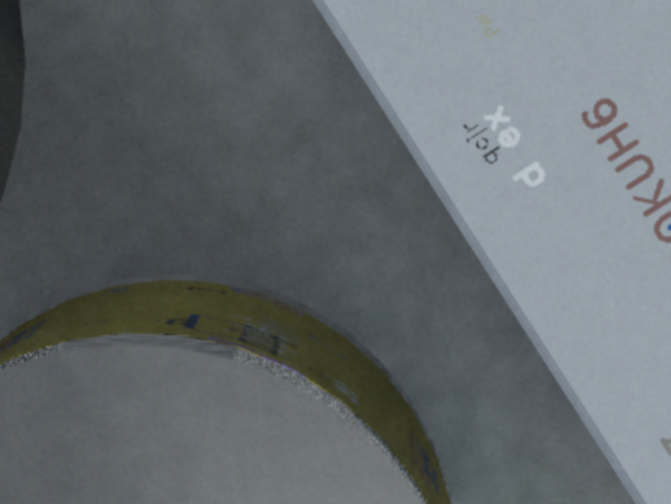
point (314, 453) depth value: 54 centimeters
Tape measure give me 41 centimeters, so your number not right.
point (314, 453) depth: 41 centimeters
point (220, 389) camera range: 41 centimeters
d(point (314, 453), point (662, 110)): 5 centimeters
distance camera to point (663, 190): 37 centimeters
